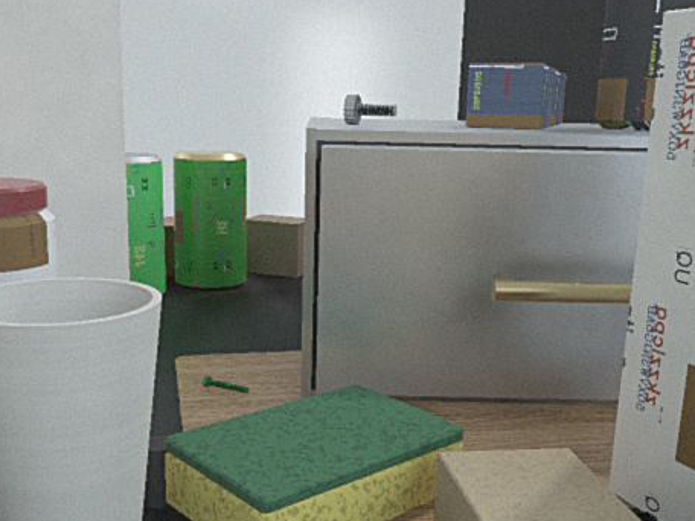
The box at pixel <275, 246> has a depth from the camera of 80 cm.
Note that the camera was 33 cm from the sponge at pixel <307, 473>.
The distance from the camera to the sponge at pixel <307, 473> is 33 cm.
